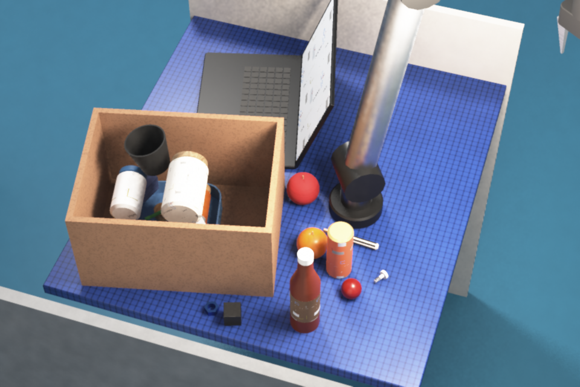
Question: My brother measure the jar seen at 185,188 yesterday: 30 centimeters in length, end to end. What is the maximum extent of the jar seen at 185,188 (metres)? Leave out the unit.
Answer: 0.3

